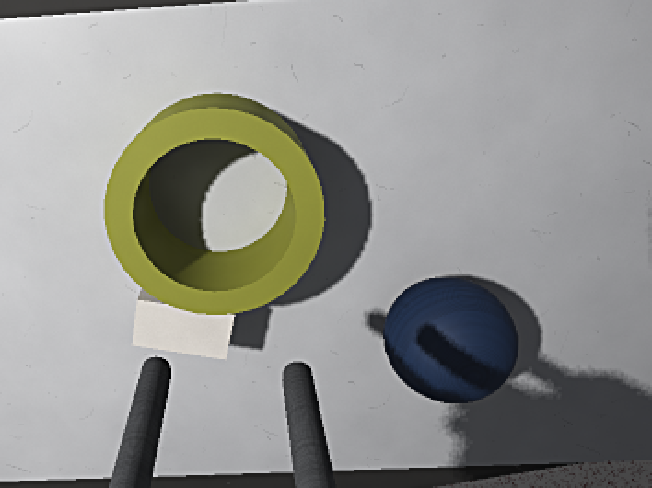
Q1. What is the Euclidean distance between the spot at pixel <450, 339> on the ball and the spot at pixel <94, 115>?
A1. About 21.1 centimeters apart.

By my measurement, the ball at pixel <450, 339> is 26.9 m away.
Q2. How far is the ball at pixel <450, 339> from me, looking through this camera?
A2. That 26.9 m doesn't fit this picture. I'd estimate 26.9 centimeters.

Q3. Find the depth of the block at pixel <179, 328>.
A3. 27.4 centimeters or so.

